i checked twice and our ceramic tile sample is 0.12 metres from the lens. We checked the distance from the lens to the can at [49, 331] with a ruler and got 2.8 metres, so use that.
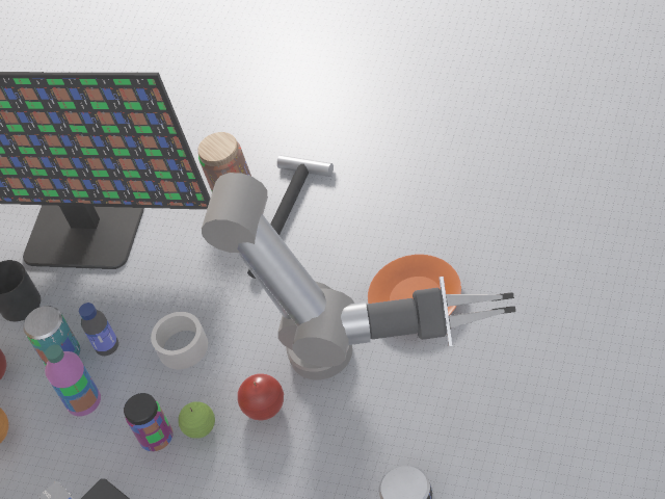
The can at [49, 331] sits 2.8 metres from the camera.
